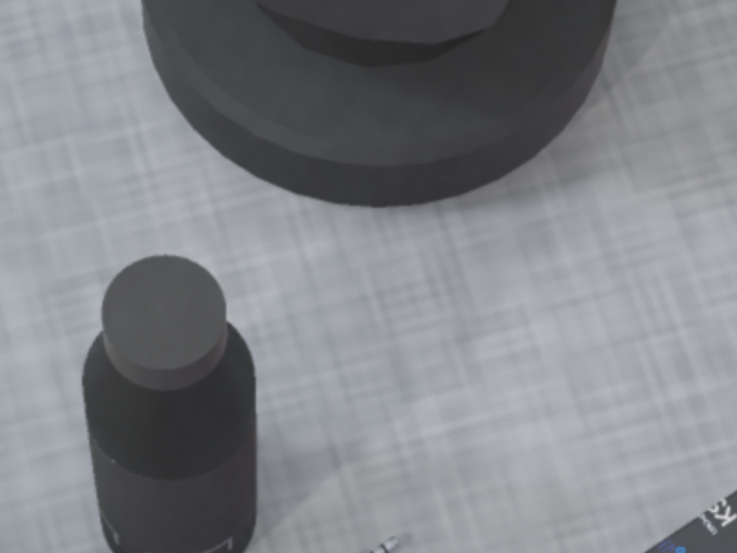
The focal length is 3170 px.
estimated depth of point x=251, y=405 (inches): 31.2
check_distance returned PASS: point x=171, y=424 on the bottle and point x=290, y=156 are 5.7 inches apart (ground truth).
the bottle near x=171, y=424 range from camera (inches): 30.6
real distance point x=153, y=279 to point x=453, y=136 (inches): 6.3
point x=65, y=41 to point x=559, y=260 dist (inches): 6.4
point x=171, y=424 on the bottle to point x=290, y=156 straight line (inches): 5.7
